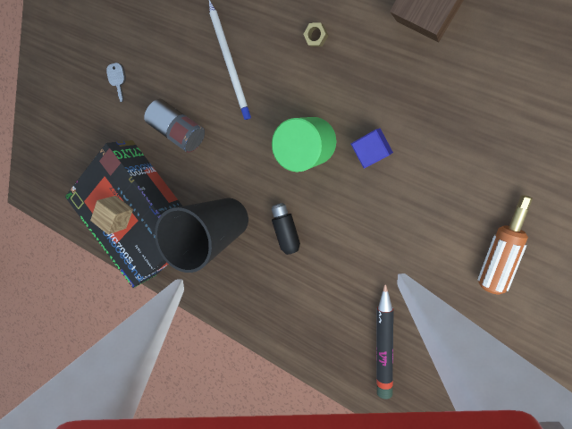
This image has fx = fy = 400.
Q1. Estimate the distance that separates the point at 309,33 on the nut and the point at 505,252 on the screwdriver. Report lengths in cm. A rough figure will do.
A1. roughly 27 centimetres

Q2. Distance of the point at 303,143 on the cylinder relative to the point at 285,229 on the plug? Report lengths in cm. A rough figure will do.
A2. roughly 10 centimetres

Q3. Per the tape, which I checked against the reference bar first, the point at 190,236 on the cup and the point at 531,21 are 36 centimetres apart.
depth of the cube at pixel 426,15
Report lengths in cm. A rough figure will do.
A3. roughly 31 centimetres

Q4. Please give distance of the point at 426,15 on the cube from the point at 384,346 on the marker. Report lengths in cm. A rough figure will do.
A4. roughly 30 centimetres

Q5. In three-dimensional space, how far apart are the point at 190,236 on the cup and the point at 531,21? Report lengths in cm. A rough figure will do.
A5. 36 centimetres

